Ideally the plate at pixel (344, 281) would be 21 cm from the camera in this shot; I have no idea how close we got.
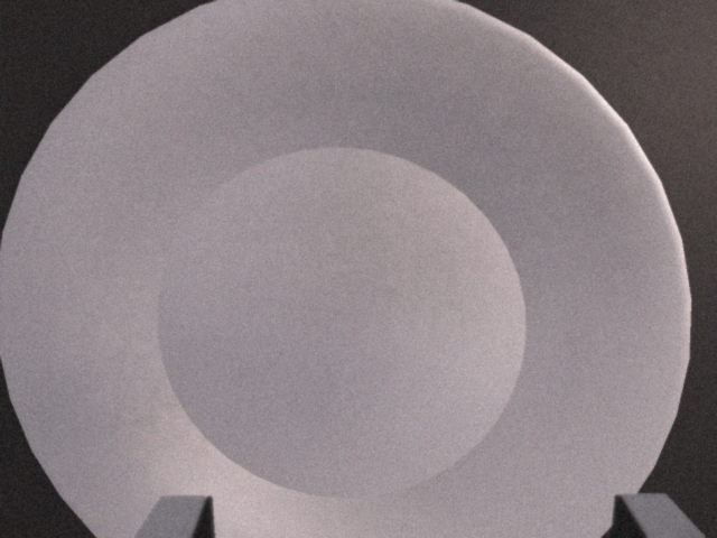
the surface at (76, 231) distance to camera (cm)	22
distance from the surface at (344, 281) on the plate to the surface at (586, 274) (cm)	8
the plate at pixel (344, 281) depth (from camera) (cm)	23
